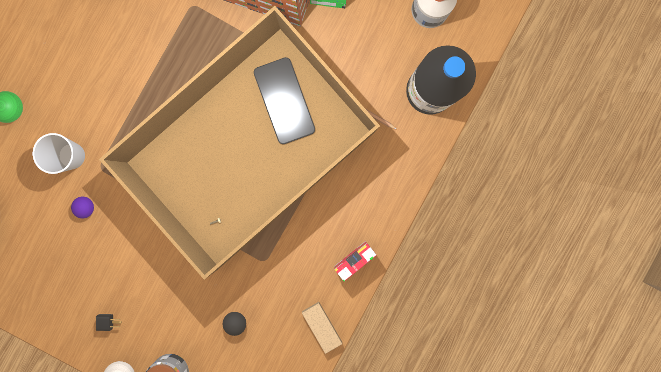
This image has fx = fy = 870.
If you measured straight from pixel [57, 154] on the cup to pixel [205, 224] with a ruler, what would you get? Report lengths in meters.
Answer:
0.3 m
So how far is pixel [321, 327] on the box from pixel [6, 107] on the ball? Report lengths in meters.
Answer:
0.68 m
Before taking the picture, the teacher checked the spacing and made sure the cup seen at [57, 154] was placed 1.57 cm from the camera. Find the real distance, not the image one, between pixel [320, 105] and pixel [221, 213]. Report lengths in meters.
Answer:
0.27 m
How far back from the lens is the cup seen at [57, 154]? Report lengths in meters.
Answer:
It looks closer to 1.57 m, so I'd double-check that 1.57 cm.
